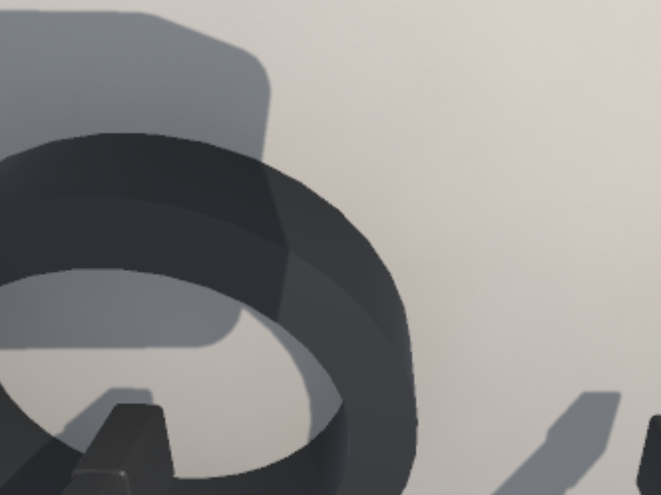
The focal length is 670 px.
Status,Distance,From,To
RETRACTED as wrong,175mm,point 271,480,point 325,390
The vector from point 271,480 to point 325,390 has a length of 27mm.
